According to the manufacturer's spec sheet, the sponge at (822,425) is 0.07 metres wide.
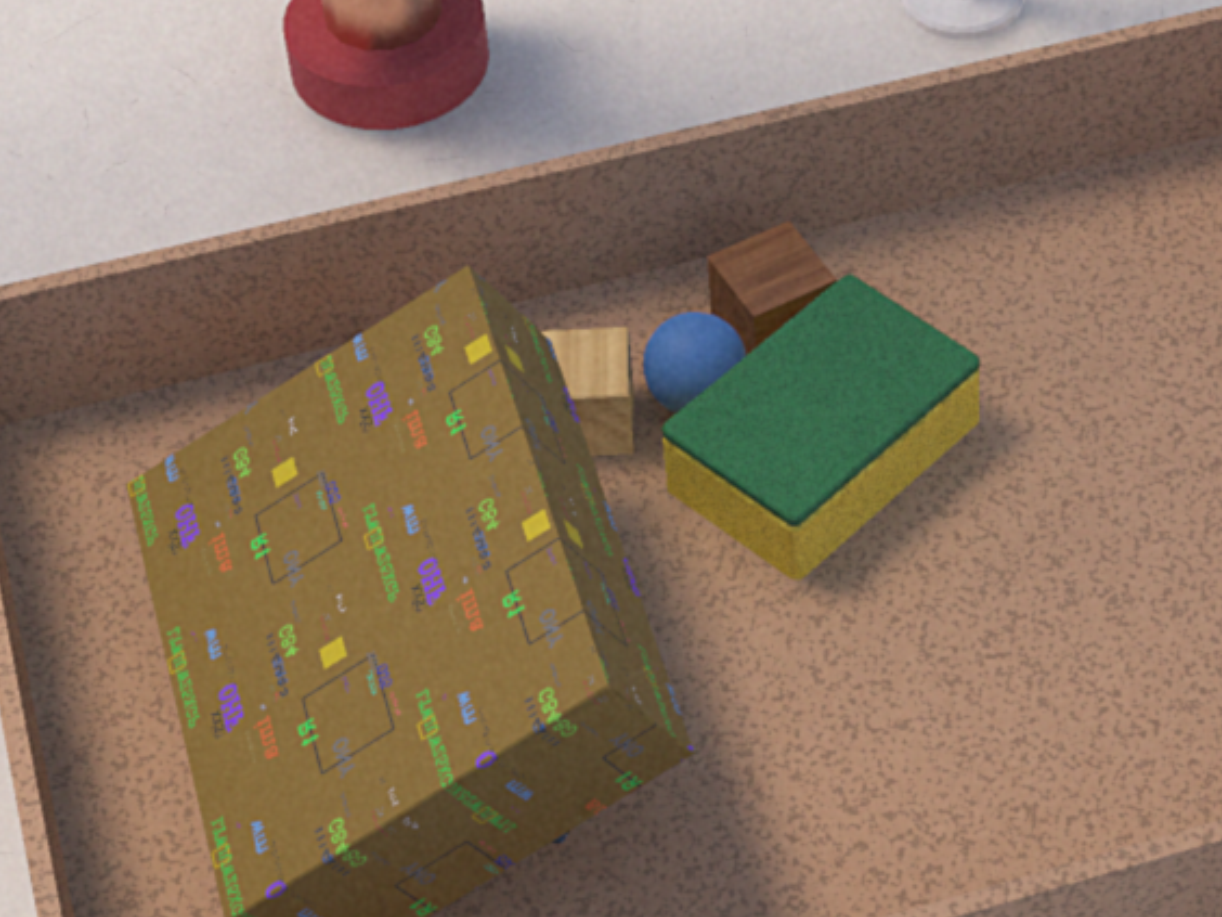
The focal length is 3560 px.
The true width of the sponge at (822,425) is 0.07 metres.
